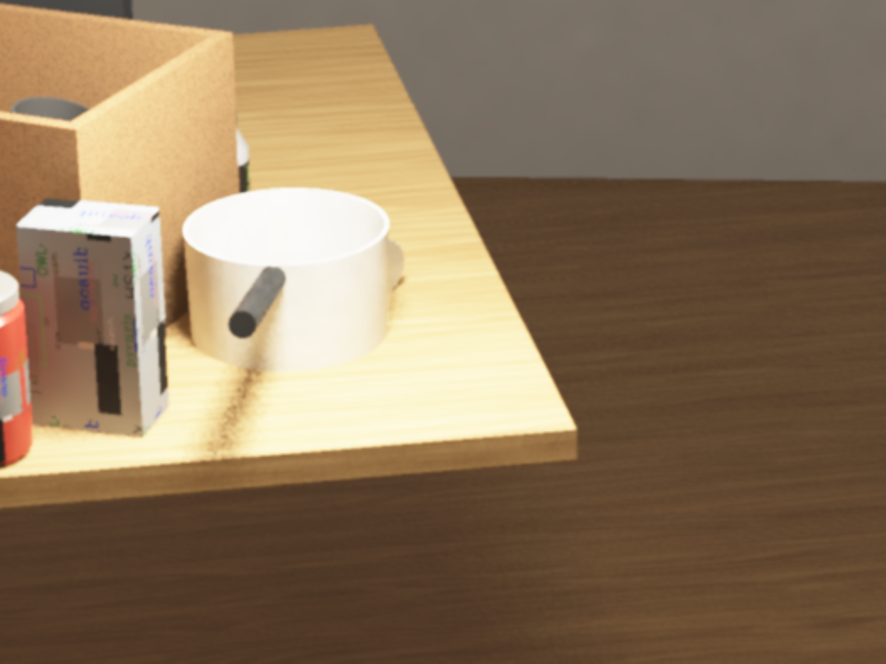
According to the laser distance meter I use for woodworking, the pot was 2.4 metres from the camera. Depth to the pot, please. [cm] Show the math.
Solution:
Depth = 240.0 cm (your figure)
Answer: 240.0 cm
